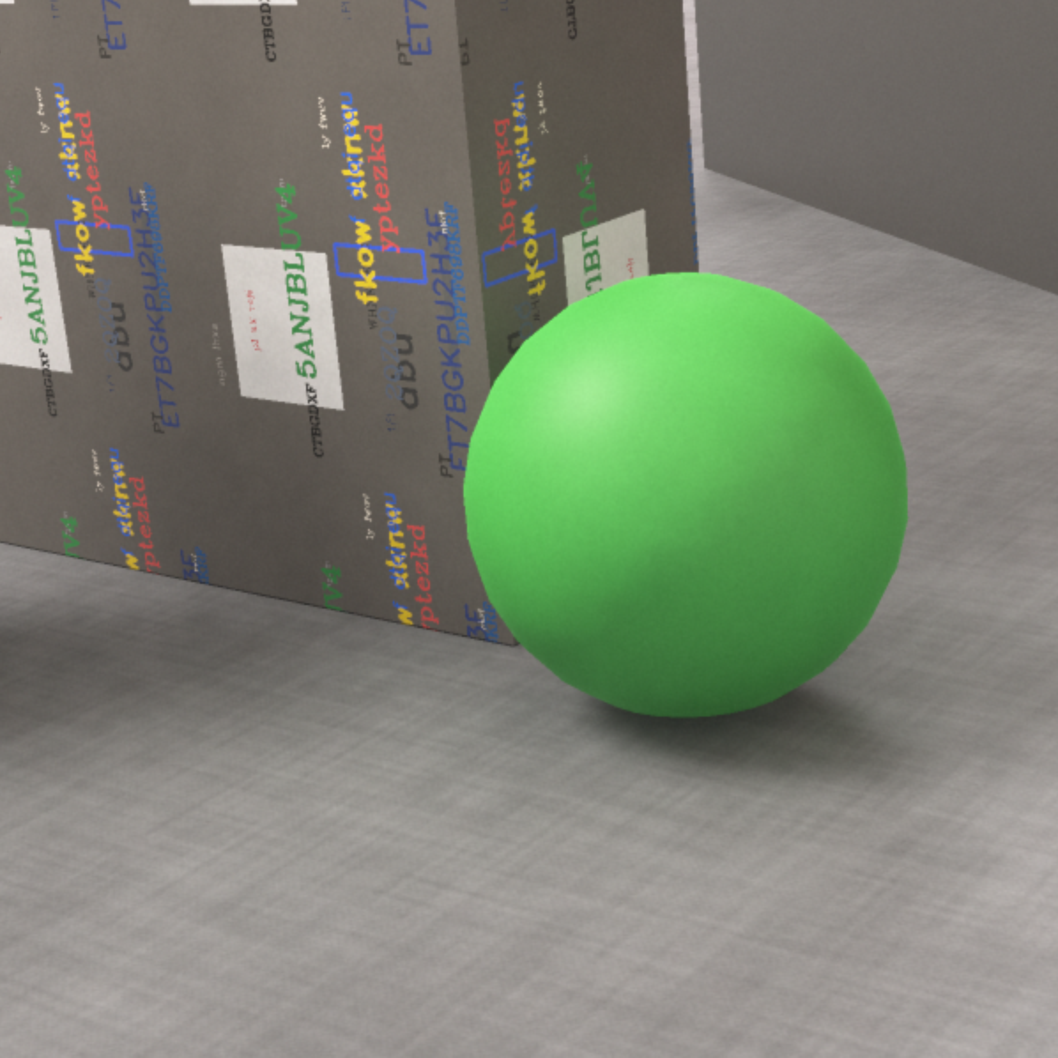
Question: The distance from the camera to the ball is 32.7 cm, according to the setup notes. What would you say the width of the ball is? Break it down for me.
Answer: Depth = 32.7 cm, as given
Opposite edges: (529, 339), (842, 652)
Size in pixels = sqrt((842 - 529)^2 + (652 - 339)^2) = 443 px
Focal length ≈ 2250 px
Physical size = depth * size in pixels / focal length = 32.7 * 443 / 2250 = 6.4 cm
